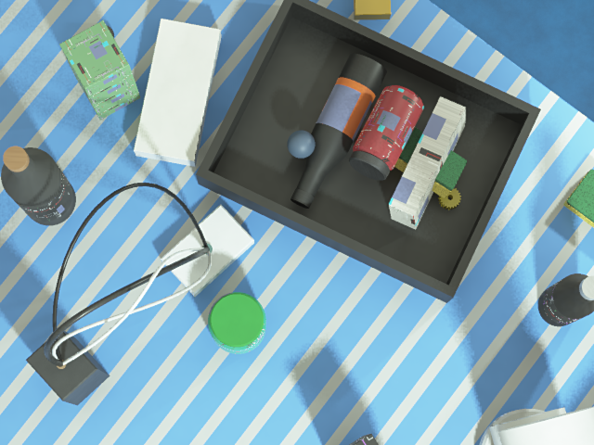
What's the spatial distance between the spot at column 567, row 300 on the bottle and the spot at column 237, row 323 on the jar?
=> Approx. 1.5 ft.
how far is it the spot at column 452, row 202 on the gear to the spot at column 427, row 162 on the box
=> Approx. 0.3 ft.
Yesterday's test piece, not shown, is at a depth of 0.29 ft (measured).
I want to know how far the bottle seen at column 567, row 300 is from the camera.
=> Approx. 6.5 ft.
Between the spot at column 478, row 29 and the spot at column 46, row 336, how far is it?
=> Approx. 4.2 ft.
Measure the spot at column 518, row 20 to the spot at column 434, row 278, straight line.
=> Approx. 3.6 ft.
